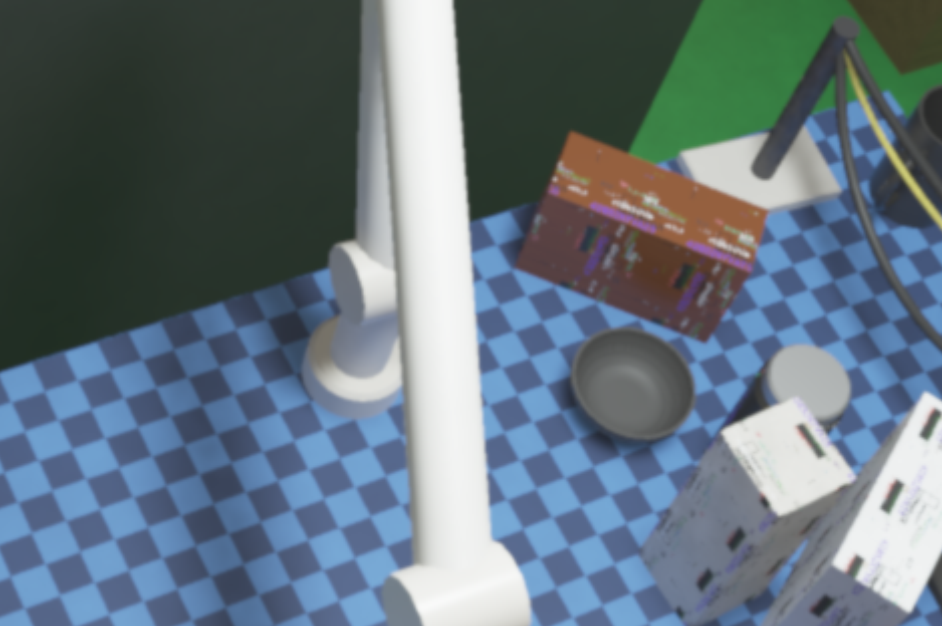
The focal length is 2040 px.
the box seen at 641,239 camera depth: 1.52 m
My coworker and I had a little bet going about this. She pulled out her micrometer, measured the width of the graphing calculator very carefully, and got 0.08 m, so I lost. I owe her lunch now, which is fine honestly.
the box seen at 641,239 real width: 0.16 m
